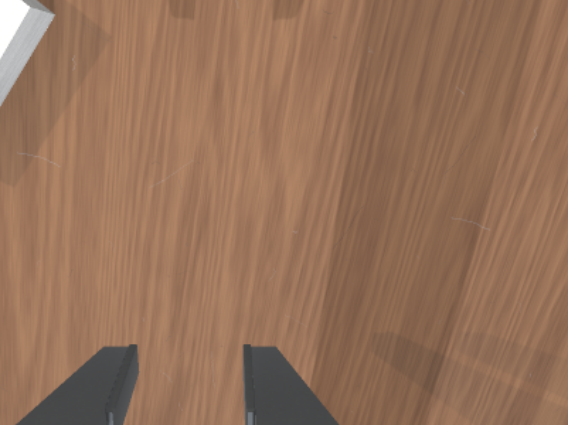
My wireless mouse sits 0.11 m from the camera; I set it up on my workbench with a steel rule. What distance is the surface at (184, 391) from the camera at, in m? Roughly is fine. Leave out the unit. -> 0.2
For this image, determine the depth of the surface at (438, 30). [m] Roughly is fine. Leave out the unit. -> 0.17
